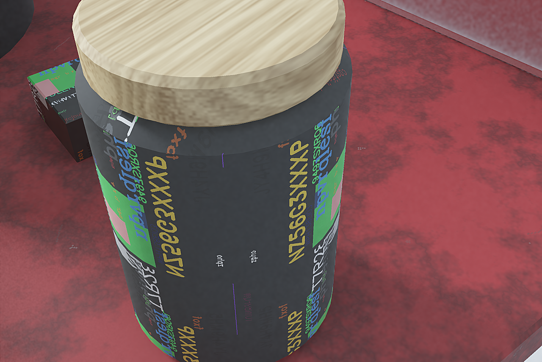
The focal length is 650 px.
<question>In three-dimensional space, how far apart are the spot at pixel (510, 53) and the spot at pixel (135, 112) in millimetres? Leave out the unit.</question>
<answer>276</answer>
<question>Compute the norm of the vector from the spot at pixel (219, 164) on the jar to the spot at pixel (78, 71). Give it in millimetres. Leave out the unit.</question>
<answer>56</answer>
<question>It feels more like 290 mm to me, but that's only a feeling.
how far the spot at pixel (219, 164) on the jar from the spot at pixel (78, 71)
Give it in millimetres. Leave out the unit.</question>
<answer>56</answer>
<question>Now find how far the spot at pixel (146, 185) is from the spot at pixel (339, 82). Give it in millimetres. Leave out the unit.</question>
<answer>60</answer>
